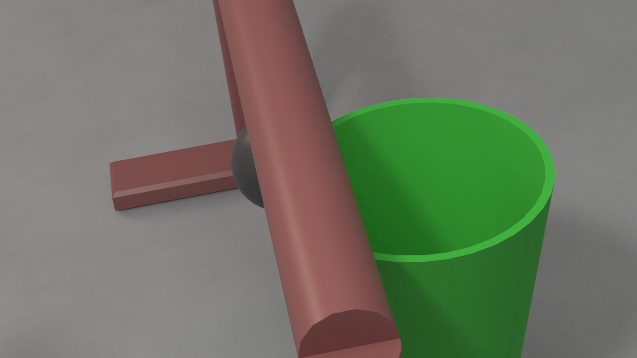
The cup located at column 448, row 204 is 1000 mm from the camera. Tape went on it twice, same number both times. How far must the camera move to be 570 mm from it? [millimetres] 430 mm
